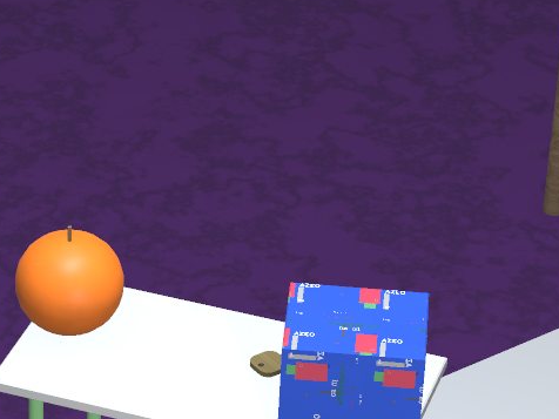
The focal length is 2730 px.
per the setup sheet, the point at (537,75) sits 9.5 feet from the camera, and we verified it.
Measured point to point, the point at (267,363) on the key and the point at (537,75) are 5.4 feet apart.
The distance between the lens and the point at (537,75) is 9.5 feet.
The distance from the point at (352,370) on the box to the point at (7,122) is 5.2 feet.
